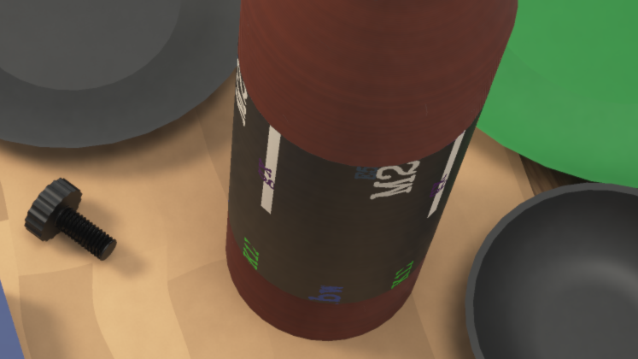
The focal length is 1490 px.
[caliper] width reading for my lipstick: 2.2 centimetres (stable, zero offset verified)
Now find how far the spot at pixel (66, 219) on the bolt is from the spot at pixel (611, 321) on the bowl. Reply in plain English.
It's about 21 centimetres.
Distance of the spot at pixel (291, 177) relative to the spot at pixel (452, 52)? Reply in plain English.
About 7.9 centimetres apart.
